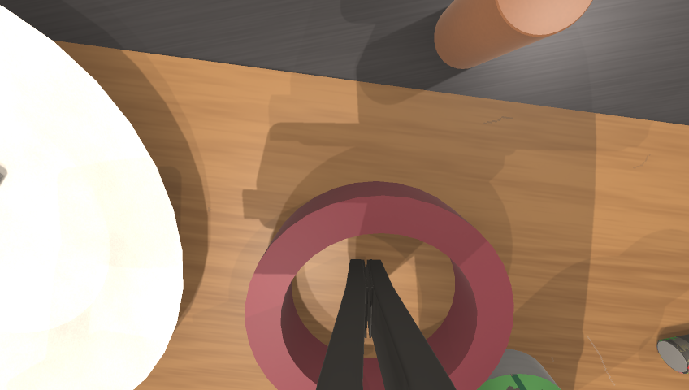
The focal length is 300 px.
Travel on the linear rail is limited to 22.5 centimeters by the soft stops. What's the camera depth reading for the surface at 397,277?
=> 13.7 centimeters
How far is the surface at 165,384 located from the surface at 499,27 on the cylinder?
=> 20.7 centimeters
